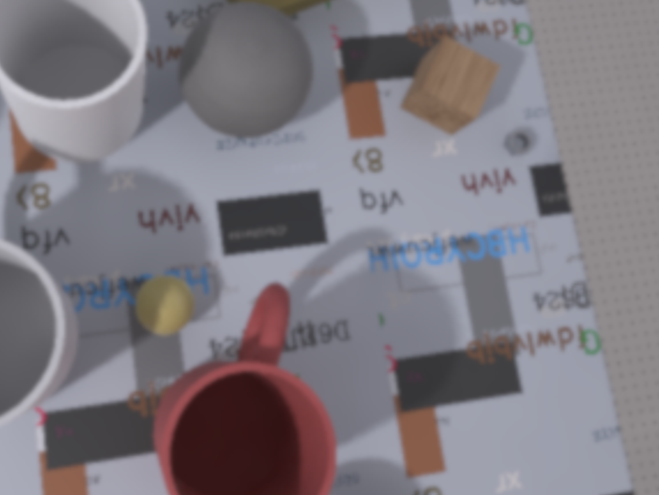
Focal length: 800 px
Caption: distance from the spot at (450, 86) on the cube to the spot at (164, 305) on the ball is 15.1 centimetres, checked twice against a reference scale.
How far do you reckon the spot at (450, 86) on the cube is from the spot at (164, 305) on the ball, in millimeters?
151
